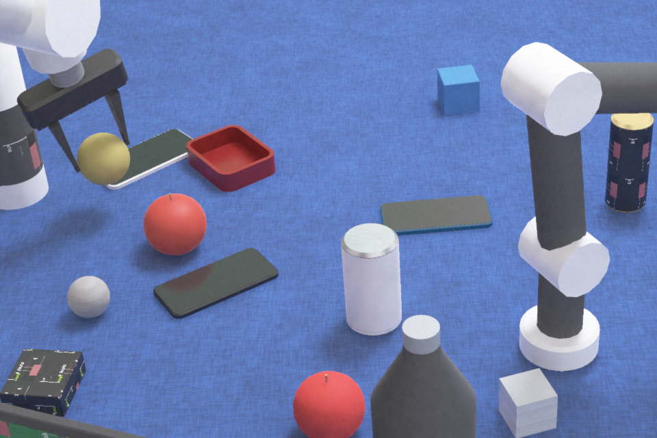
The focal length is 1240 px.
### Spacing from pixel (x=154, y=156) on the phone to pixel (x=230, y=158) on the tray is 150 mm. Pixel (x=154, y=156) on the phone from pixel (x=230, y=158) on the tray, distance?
150 mm.

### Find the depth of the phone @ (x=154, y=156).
Around 2404 mm.

